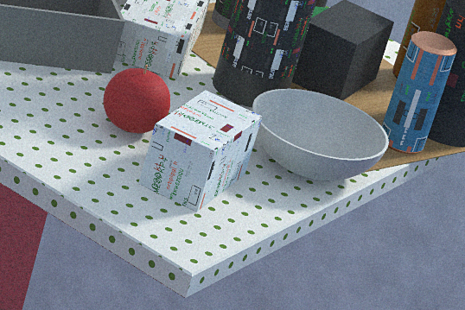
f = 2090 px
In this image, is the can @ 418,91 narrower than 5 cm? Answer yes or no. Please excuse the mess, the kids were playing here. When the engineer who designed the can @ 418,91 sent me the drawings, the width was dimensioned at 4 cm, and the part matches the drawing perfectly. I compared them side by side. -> yes
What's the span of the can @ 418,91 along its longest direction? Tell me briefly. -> It's 11 cm long.
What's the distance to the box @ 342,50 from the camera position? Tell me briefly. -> It's 186 cm away.
